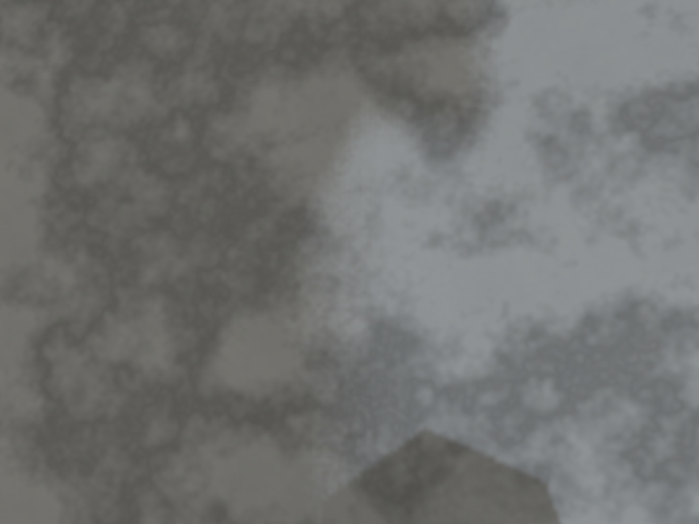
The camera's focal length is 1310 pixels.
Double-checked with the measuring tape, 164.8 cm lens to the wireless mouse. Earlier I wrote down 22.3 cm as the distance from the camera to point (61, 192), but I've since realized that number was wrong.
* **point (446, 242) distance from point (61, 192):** 7.9 cm
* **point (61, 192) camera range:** 26.1 cm
